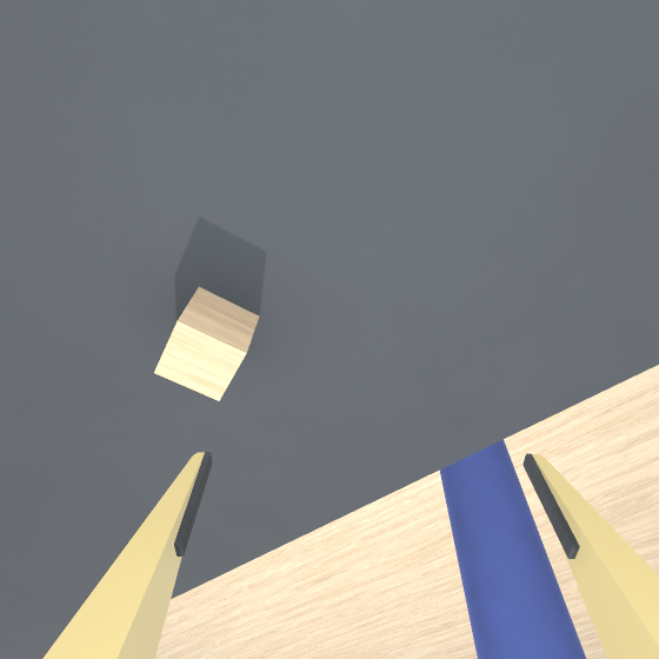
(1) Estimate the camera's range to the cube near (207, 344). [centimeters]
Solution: 19.6 cm
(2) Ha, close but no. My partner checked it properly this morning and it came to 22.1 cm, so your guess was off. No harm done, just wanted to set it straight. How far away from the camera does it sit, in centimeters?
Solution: 22.1 cm
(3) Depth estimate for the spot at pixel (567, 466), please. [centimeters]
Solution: 157.3 cm
